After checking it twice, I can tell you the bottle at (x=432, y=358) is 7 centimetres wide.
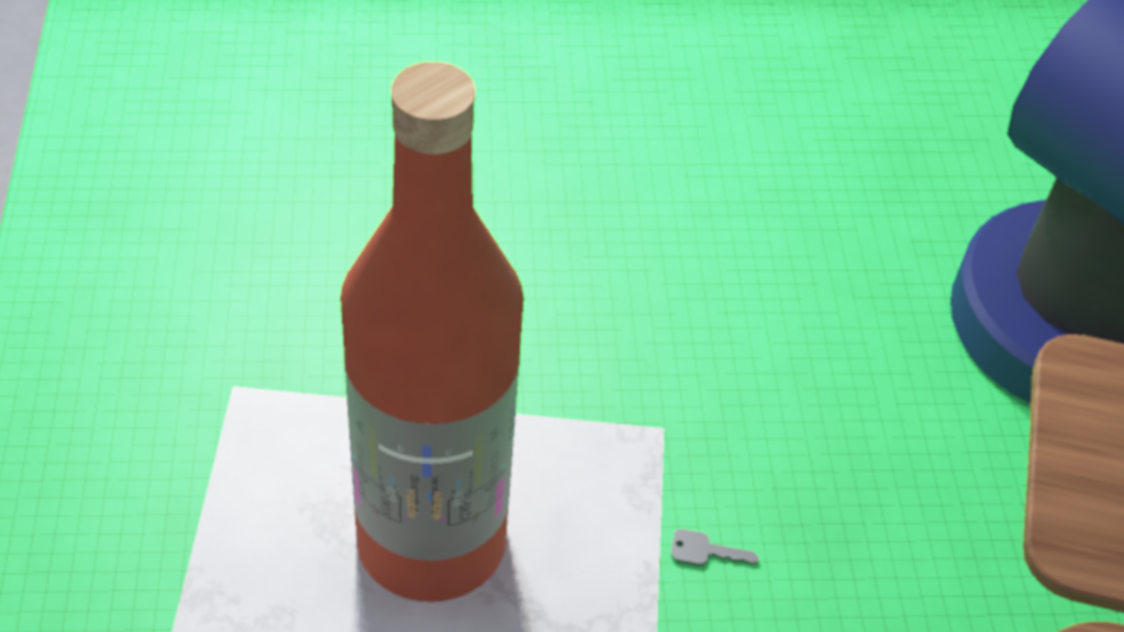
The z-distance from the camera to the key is 78 centimetres.
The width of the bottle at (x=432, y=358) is 7 centimetres.
